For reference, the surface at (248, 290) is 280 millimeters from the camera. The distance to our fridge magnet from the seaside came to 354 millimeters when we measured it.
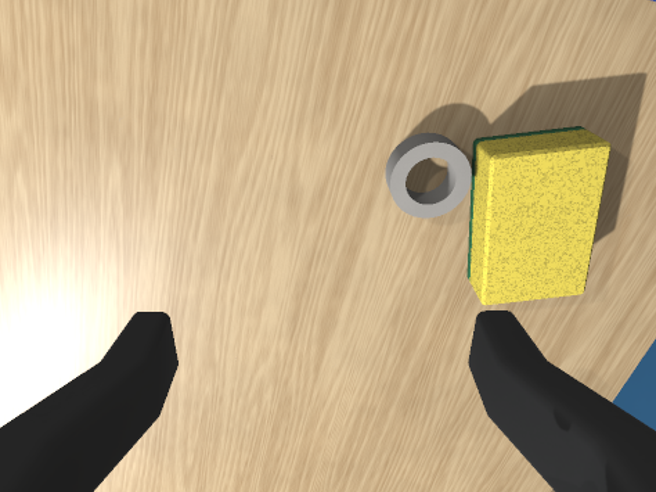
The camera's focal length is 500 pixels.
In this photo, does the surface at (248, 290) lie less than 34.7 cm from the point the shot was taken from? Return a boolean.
True
